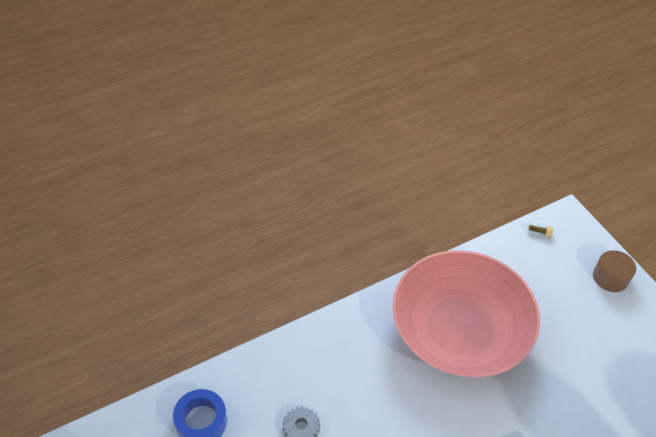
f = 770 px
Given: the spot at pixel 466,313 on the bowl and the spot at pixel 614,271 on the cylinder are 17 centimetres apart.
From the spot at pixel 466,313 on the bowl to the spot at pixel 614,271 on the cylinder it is 17 centimetres.
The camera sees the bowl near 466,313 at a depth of 83 centimetres.
